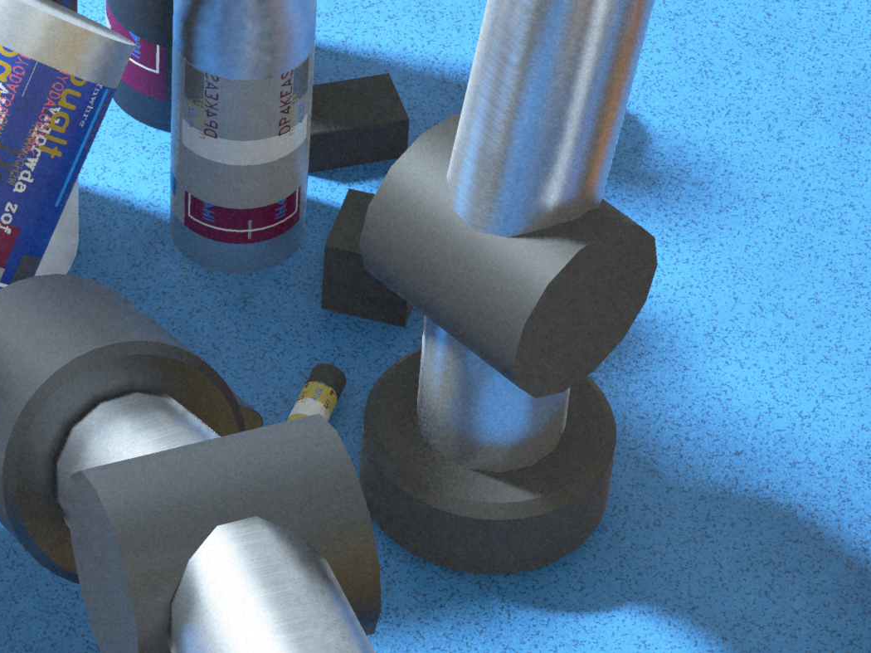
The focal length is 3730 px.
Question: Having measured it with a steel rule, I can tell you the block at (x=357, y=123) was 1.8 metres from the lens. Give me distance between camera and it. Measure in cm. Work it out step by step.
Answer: Distance ≈ 180.0 cm (from the question)
There's nothing to calculate: the depth is 180.0 cm.
